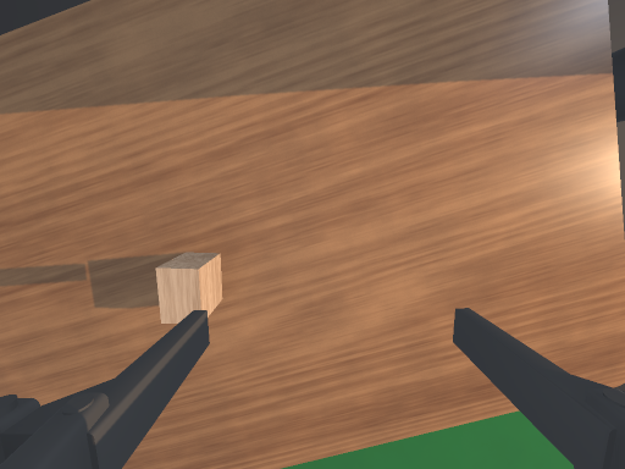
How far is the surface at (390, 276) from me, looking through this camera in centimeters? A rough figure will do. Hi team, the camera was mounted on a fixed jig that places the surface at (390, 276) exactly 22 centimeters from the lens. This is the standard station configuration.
22 centimeters.
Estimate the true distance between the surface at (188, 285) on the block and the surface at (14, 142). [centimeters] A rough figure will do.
19 centimeters.
